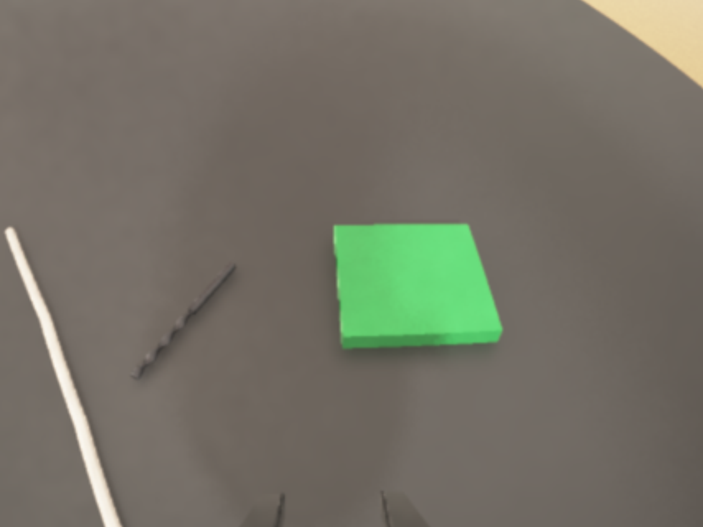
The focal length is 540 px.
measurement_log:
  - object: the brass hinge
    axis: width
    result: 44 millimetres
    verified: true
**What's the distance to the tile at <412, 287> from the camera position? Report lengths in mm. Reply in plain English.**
It's about 191 millimetres away.

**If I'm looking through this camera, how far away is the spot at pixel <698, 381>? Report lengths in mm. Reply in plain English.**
I'd estimate 172 millimetres.

